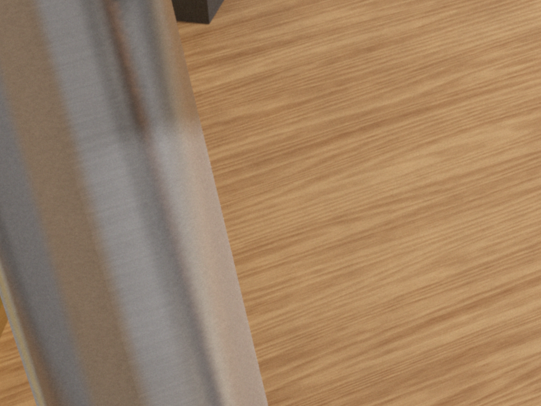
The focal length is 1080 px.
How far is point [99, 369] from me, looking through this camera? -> 28cm
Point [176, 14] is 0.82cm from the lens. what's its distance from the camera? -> 0.82cm can't be right. It looks like about 87.2cm.
